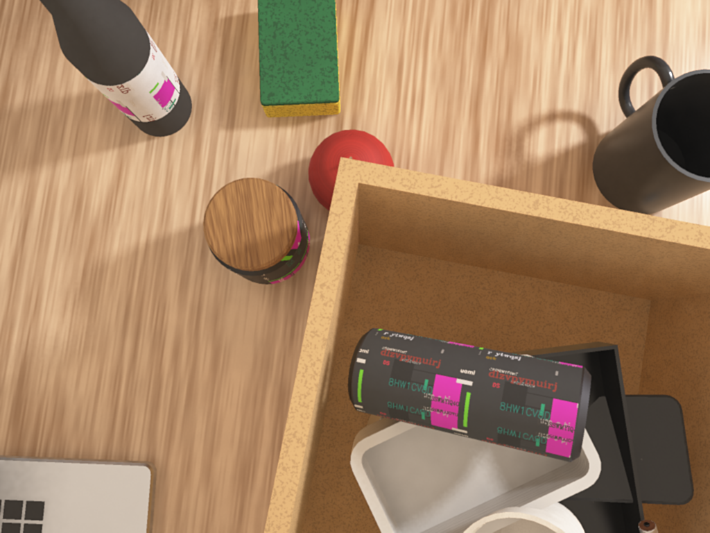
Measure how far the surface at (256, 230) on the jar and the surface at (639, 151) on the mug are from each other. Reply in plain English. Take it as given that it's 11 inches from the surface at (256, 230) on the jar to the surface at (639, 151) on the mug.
A string stretched from the surface at (256, 230) on the jar to the surface at (639, 151) on the mug would measure 11 inches.
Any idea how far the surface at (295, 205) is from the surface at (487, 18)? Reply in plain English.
In the real scene, the surface at (295, 205) and the surface at (487, 18) are separated by 10.1 inches, point to point.
